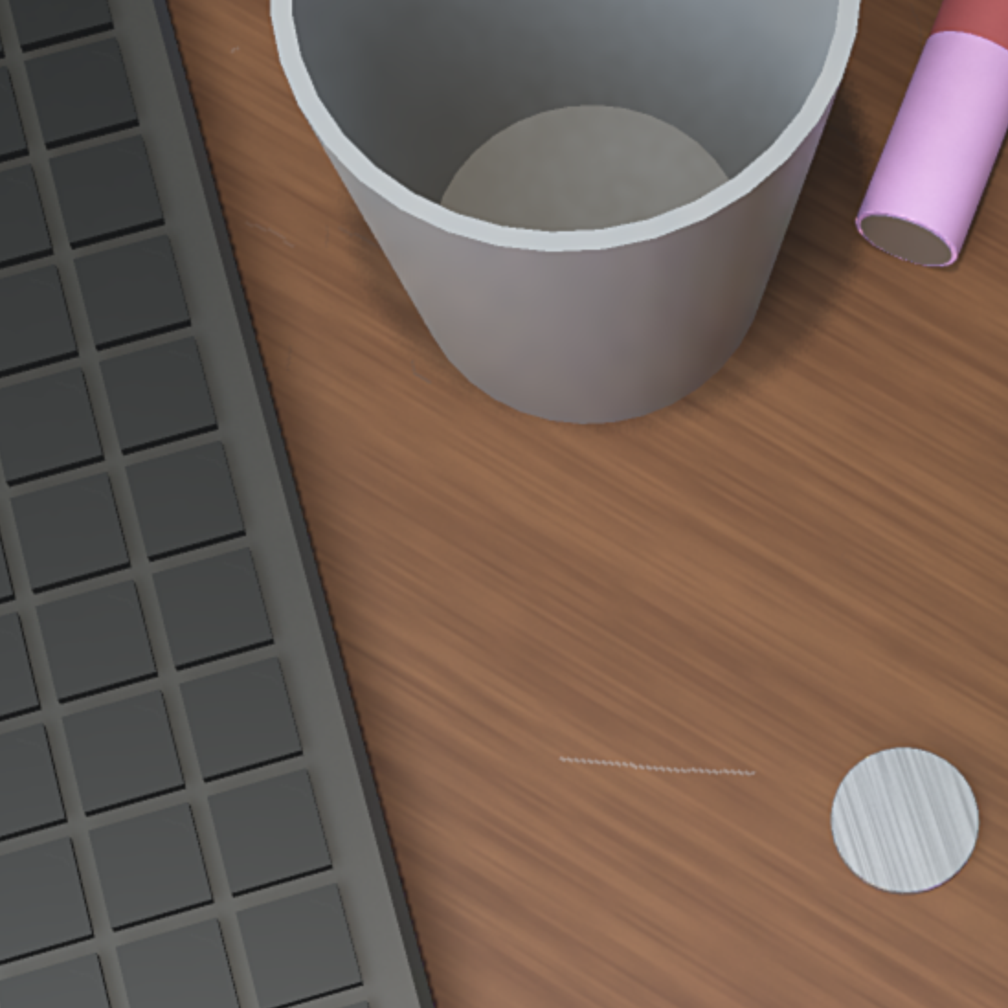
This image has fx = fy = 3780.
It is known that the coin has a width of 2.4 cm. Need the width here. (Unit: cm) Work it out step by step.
Actual size ≈ 2.4 cm (your figure)
There's nothing to calculate: the width is 2.4 cm.
